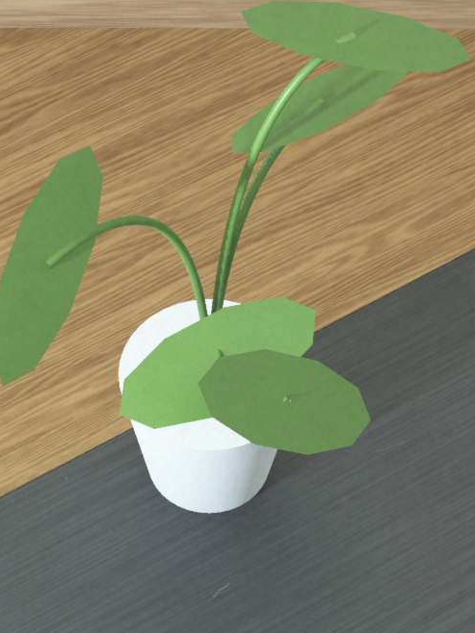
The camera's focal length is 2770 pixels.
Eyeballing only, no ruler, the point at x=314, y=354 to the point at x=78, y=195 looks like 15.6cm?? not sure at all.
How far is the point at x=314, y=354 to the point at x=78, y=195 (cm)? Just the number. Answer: 30.8
